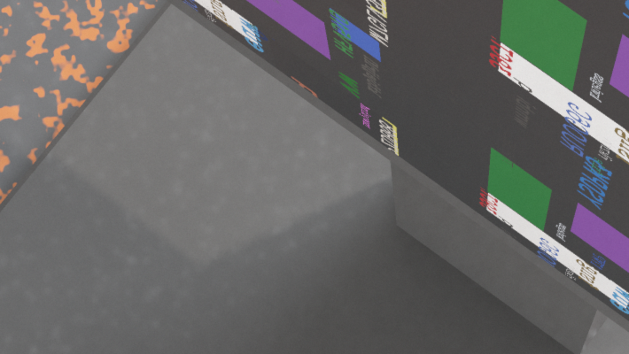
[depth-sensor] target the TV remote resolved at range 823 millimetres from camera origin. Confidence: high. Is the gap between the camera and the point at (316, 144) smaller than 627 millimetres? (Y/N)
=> Y
